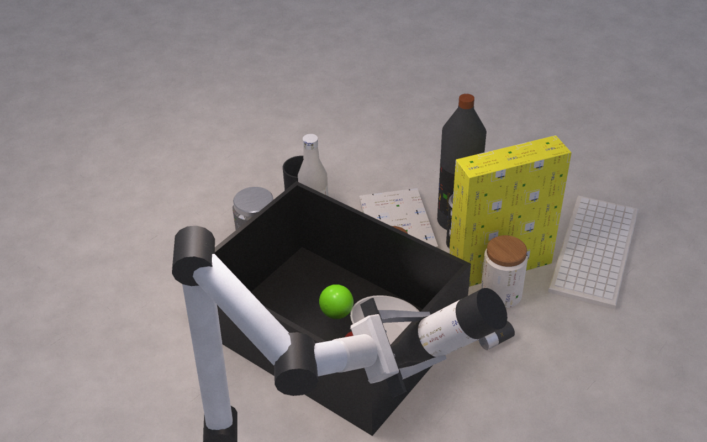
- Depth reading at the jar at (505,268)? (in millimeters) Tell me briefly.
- About 1647 mm from the camera.
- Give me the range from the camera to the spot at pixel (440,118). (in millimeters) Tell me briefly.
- Roughly 2197 mm from the viewpoint.
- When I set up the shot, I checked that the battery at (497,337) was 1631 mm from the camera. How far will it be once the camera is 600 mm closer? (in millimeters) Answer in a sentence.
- It works out to 1031 mm.
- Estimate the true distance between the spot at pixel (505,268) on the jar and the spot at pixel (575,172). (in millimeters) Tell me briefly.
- 487 mm
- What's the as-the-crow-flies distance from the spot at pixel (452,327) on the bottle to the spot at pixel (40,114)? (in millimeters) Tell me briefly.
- Straight line: 1446 mm.
